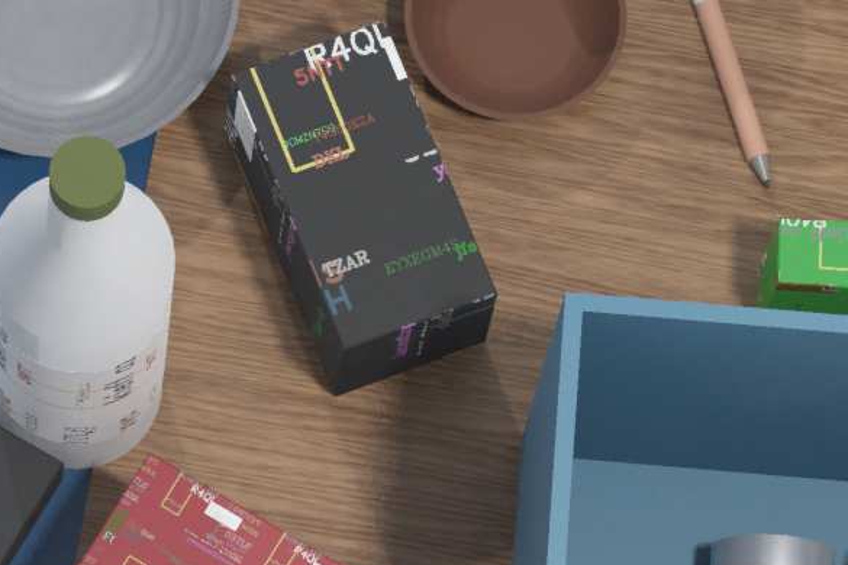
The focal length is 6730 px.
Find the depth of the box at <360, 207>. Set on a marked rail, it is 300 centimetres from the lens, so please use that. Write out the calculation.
Depth ≈ 300.0 cm (given)
So the depth is 300.0 cm.
